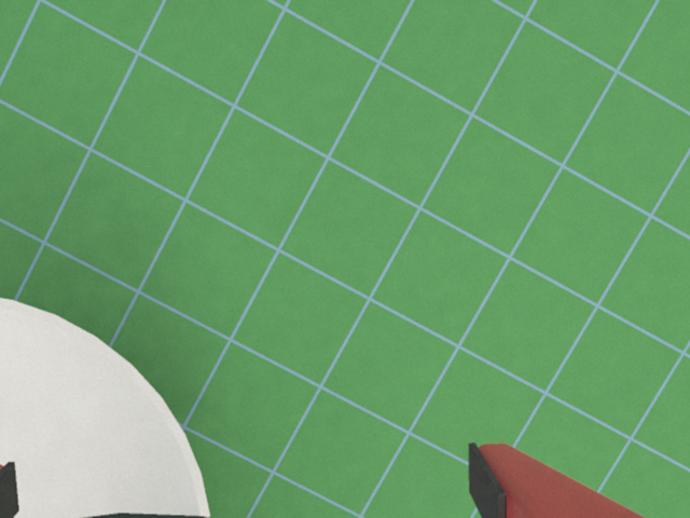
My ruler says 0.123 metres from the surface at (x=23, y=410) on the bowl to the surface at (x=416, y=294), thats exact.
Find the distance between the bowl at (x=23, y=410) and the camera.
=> 0.202 metres
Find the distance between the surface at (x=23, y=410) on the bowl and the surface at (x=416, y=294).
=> 0.123 metres
